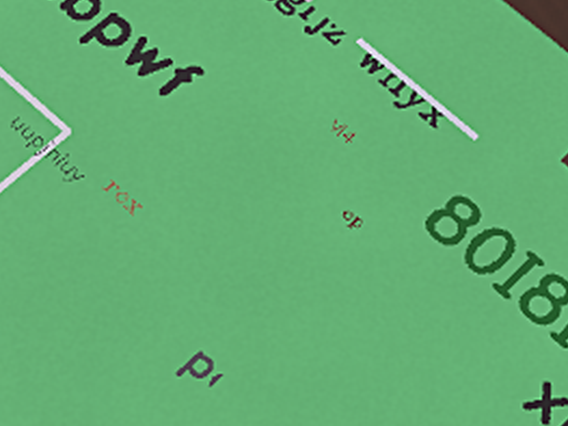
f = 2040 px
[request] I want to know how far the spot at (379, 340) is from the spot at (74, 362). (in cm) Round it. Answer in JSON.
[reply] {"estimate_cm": 4}
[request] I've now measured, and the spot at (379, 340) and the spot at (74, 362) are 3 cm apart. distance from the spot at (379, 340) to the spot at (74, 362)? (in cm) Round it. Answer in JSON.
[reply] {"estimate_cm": 3}
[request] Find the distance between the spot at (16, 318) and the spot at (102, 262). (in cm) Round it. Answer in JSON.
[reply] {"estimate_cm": 1}
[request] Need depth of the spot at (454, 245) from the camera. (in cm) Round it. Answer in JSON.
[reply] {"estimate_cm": 21}
